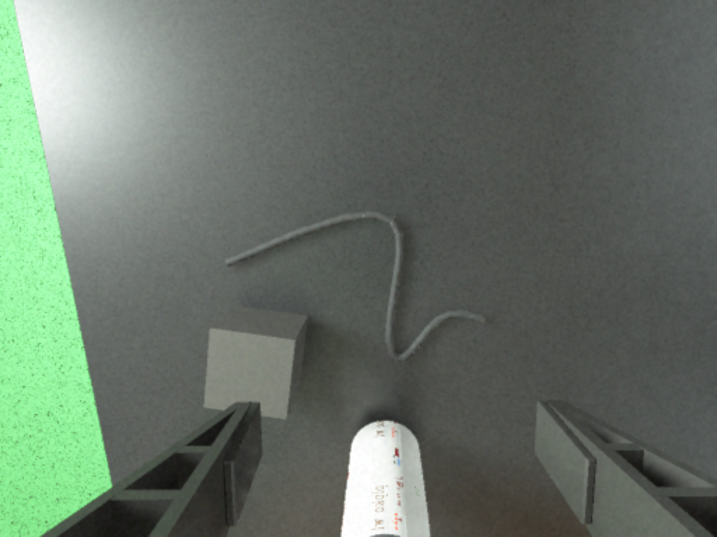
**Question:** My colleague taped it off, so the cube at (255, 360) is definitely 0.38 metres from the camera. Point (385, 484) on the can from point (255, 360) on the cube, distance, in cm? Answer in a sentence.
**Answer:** It comes to 13 cm.

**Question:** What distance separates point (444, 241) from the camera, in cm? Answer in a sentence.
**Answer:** The depth is 42.1 cm.

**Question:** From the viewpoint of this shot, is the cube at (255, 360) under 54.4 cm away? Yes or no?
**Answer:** Yes.

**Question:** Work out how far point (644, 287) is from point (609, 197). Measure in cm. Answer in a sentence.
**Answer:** It comes to 8.2 cm.

